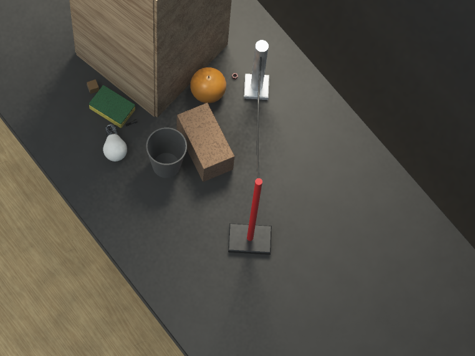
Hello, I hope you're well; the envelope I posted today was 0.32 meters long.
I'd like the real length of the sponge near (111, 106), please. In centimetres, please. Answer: 10 centimeters.
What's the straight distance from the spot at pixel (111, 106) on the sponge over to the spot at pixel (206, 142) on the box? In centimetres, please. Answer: 25 centimeters.
